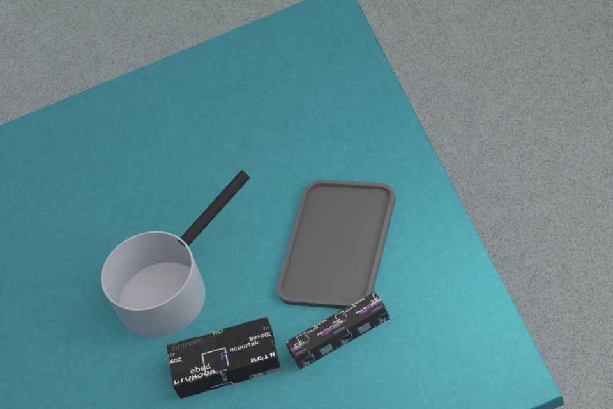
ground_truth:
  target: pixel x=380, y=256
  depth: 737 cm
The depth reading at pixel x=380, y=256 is 737 cm.
